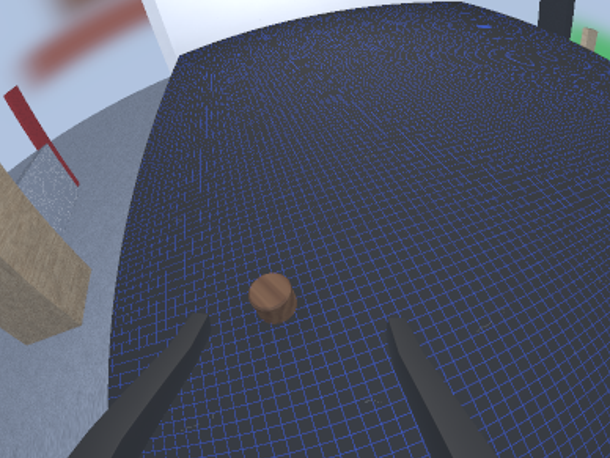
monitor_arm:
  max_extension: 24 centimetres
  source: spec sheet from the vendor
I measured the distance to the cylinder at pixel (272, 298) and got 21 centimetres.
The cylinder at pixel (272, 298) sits 21 centimetres from the camera.
